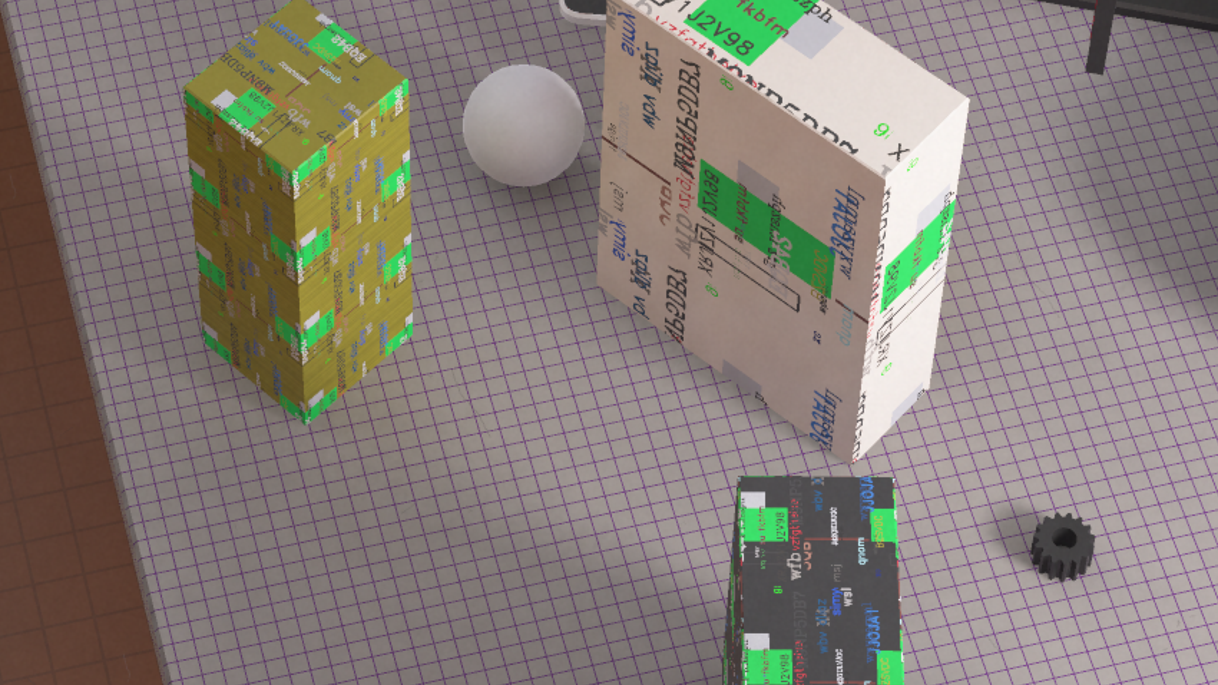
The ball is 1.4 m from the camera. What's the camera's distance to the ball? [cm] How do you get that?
Depth ~ 140.0 cm (from the question)
There's nothing to calculate: the depth is 140.0 cm.
